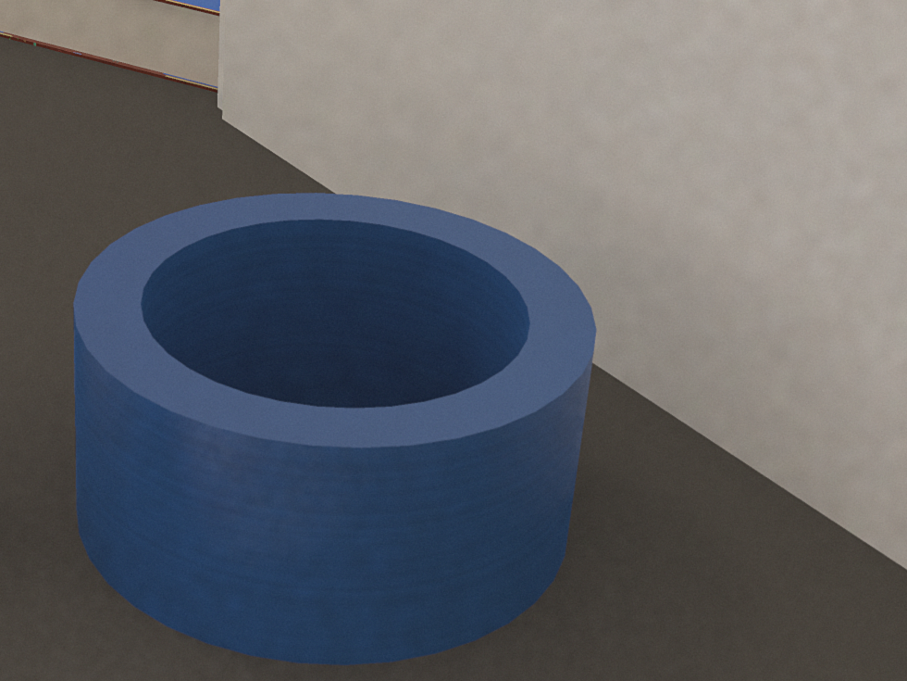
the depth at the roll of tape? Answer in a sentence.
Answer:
The roll of tape sits 0.338 meters from the camera.
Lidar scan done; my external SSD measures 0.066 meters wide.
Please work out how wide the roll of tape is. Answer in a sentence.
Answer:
The width of the roll of tape is 0.097 meters.
